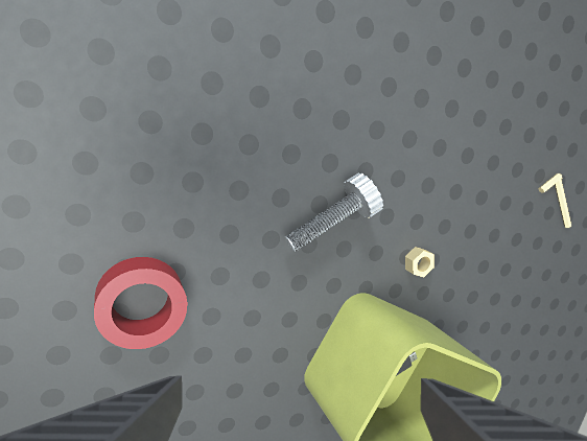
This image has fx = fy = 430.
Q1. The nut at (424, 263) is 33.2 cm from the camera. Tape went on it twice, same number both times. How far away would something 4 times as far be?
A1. 132.8 cm

